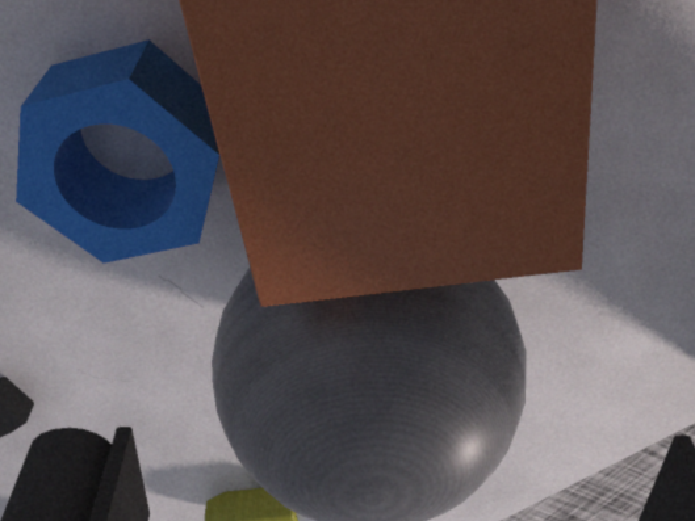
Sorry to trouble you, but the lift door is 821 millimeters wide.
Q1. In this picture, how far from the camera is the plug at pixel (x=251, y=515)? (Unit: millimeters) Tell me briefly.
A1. Around 234 millimeters.

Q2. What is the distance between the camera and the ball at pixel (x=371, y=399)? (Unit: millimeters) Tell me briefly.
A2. Roughly 132 millimeters from the viewpoint.

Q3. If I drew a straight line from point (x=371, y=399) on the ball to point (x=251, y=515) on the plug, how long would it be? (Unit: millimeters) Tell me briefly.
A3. It comes to 121 millimeters.

